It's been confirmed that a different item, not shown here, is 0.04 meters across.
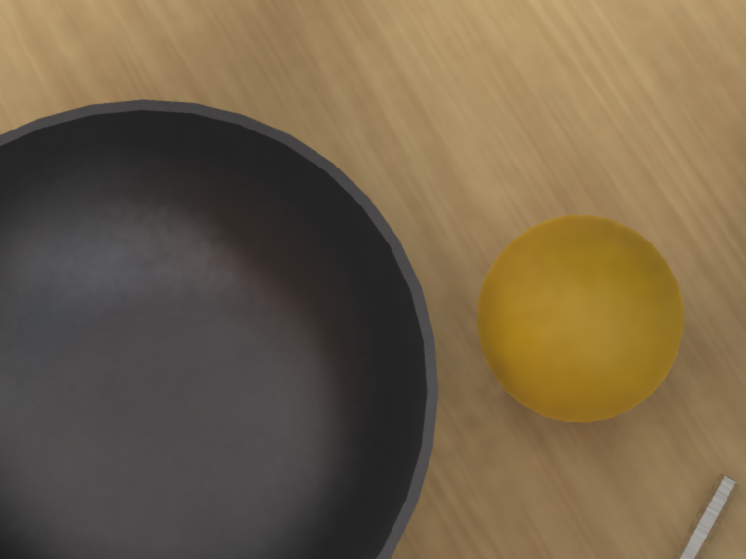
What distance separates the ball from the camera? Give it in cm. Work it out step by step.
Actual size ~ 5.5 cm
Opposite edges: (477, 318), (682, 318)
Size in the image = 682 - 477 = 205 px
Focal length ~ 1650 px
Depth = focal length * actual size / size in the image = 1650 * 5.5 / 205 = 44.3 cm
